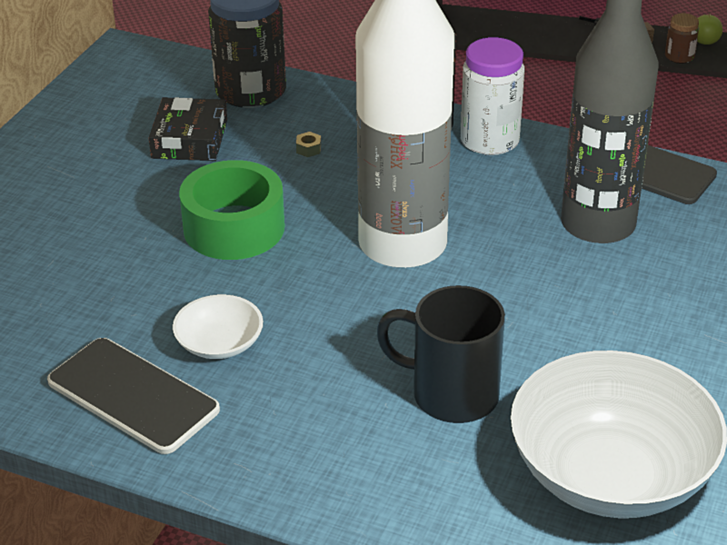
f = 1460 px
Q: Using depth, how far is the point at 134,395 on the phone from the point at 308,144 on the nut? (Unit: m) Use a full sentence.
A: The 3D distance between the point at 134,395 on the phone and the point at 308,144 on the nut comes to 0.4 meters.
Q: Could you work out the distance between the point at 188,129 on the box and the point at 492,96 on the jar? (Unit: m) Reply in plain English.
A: Straight-line distance, the point at 188,129 on the box to the point at 492,96 on the jar: 0.32 meters.
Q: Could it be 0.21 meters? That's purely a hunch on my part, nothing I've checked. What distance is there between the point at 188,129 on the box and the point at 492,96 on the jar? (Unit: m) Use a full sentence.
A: Measured in 3D, the distance from the point at 188,129 on the box to the point at 492,96 on the jar is 0.32 meters.
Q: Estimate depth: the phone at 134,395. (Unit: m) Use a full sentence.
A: Along the camera's viewing axis, the phone at 134,395 is 1.27 meters out.
